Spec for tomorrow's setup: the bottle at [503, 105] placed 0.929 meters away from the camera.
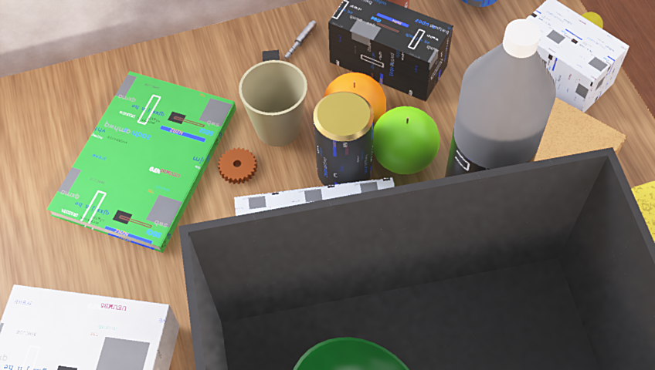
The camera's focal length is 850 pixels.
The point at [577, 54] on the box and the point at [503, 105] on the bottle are 0.298 meters apart.
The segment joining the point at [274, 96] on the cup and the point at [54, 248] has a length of 0.319 meters.
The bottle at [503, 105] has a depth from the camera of 0.769 meters.
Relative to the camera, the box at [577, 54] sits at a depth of 1.017 meters.
